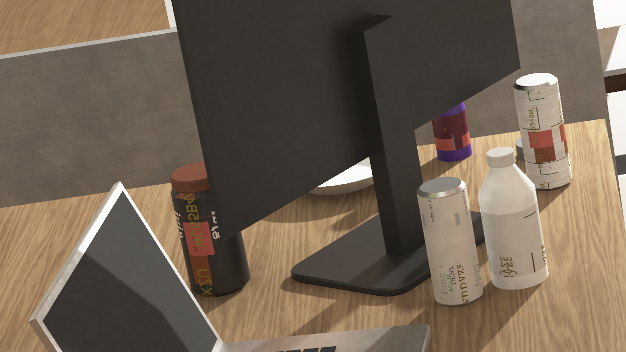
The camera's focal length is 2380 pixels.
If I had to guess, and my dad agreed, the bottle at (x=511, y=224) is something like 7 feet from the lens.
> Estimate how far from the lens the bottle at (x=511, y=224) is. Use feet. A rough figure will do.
8
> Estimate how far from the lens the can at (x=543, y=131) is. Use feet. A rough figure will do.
9
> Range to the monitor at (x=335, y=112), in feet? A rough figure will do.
9
